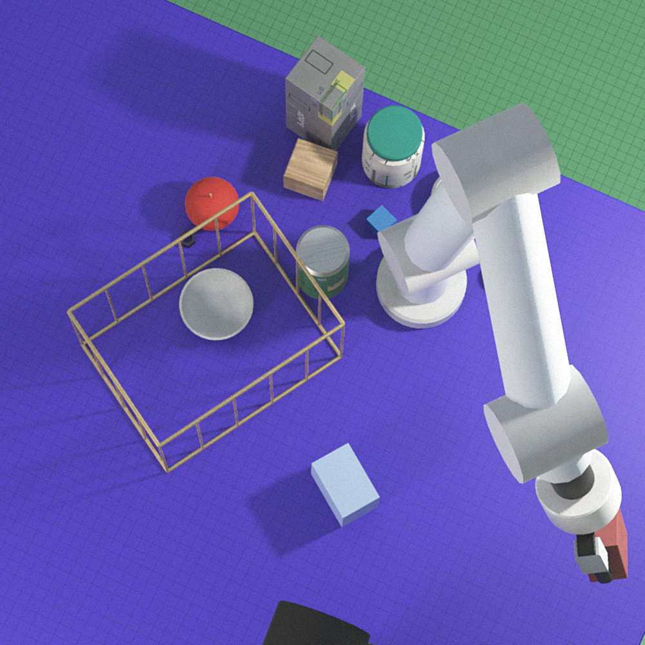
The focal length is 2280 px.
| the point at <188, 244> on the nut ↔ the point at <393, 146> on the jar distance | 1 ft |
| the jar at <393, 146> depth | 9.3 ft |
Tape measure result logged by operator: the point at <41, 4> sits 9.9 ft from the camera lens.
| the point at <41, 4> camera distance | 9.9 ft |
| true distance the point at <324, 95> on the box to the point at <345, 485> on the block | 1.6 ft |
